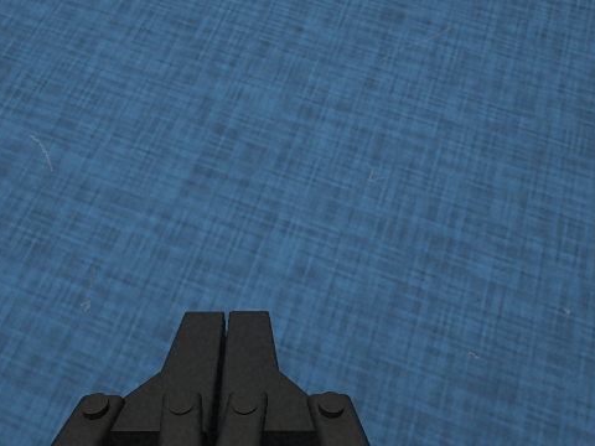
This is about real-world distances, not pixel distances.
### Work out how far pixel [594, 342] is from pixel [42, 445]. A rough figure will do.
6 in

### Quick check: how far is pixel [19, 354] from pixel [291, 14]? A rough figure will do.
6 in

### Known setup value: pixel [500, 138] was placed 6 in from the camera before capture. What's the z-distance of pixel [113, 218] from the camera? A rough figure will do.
5 in

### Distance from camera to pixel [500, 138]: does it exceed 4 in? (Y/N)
Y

